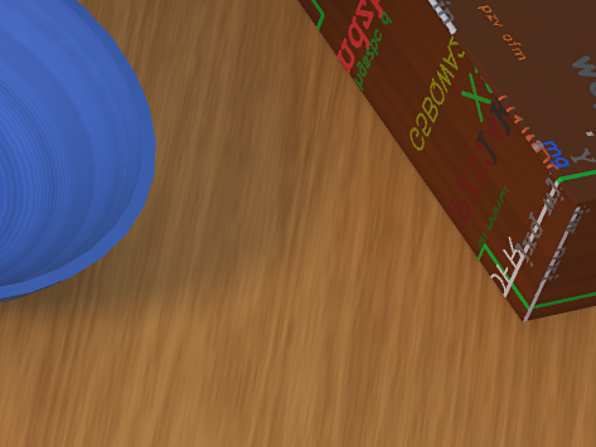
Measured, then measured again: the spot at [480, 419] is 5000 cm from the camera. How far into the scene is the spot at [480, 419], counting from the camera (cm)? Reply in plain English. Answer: I think there's been a mix-up: it looks like 116.7 cm, not 5000 cm.
